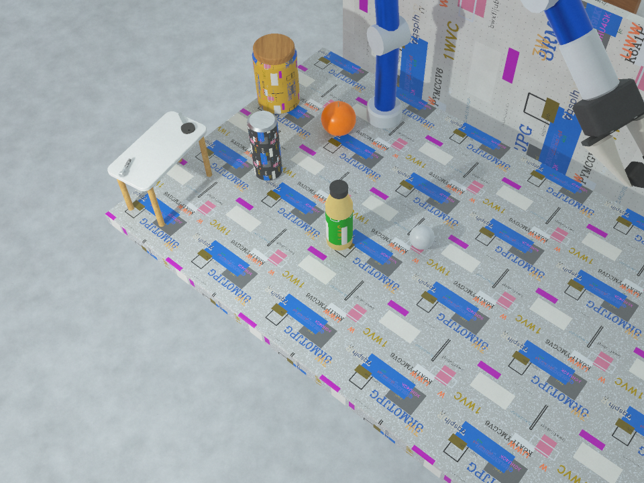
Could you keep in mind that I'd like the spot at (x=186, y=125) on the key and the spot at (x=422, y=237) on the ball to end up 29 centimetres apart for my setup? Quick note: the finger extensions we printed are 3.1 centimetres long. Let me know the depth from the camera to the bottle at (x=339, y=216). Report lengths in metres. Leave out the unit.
1.168
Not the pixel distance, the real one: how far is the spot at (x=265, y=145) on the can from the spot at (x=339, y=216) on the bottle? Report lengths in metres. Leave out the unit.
0.205
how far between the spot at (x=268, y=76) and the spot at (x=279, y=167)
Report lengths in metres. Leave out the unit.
0.184
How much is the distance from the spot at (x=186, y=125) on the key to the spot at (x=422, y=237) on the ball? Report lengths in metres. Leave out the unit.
0.458
